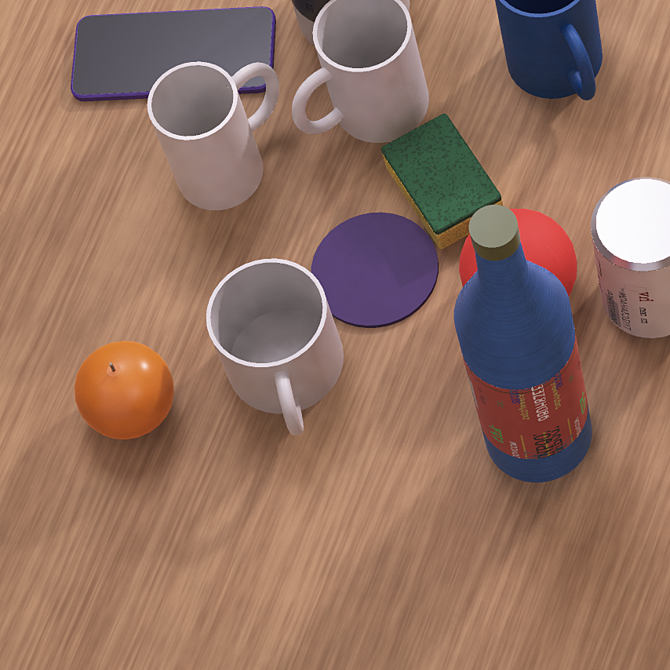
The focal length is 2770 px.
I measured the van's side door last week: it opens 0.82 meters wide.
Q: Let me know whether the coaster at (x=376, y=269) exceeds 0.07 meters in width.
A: yes
